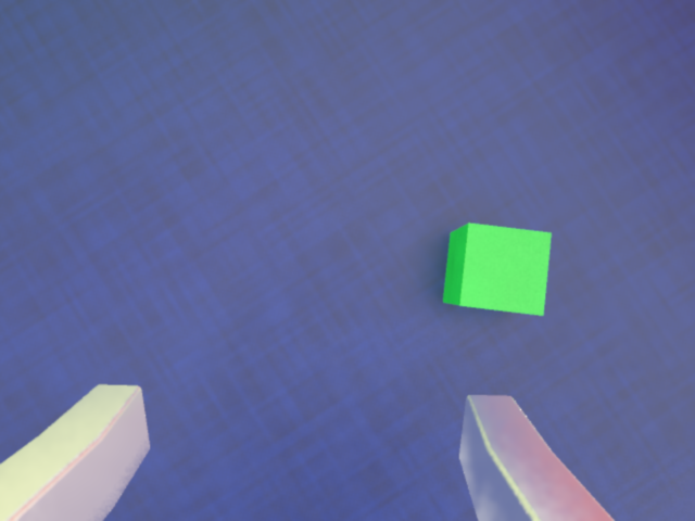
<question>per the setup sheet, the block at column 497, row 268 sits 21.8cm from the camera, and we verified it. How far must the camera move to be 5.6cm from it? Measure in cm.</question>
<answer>It works out to 16.2cm.</answer>
